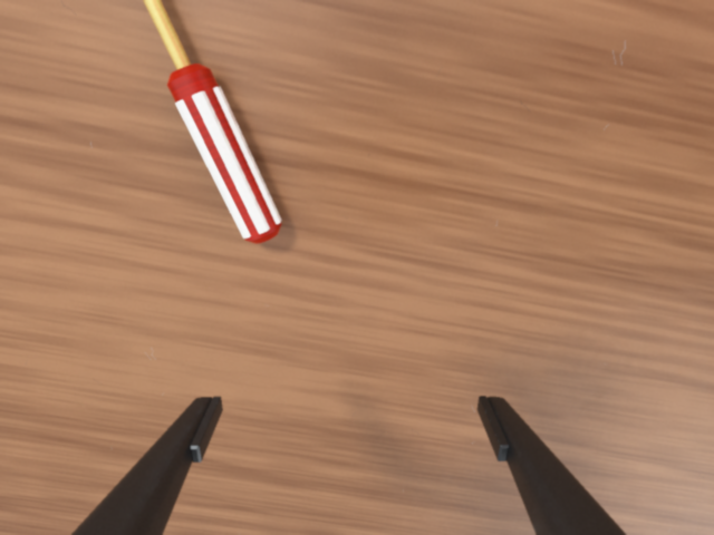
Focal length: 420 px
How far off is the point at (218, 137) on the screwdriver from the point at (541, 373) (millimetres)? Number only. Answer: 199
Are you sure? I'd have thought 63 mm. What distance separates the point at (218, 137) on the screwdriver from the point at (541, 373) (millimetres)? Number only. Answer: 199
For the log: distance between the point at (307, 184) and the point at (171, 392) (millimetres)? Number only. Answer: 144
